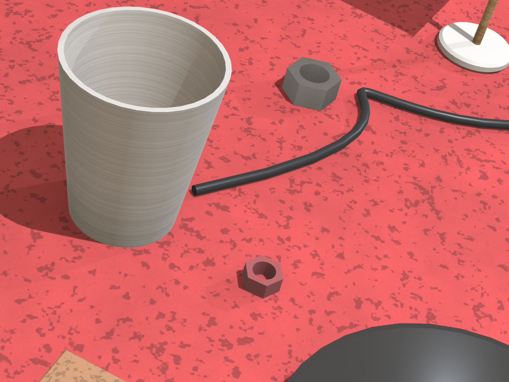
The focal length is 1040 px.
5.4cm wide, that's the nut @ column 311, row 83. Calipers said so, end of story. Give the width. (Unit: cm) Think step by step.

Physical size: about 5.4 cm (given)
There's nothing to calculate: the width is 5.4 cm.
